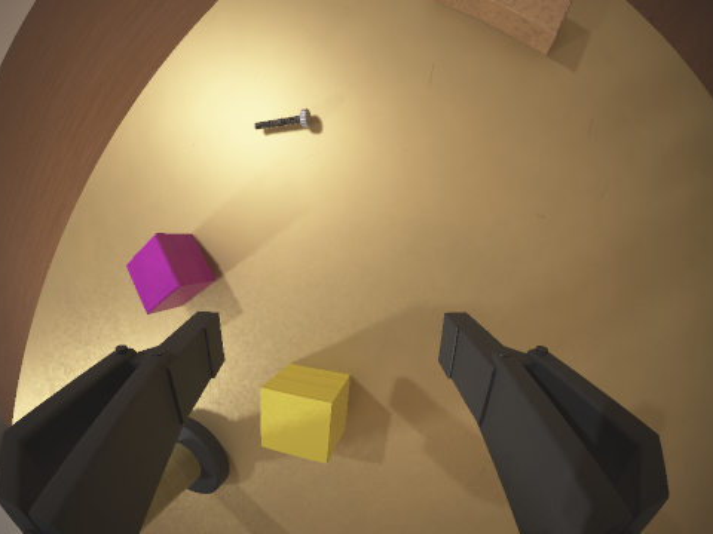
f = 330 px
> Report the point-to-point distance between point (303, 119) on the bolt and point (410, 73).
~3.4 inches
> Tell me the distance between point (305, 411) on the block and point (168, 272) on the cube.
~5.4 inches
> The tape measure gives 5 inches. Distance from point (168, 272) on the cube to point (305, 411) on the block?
5 inches
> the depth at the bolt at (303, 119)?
~8 inches
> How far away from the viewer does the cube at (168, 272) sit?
~7.8 inches
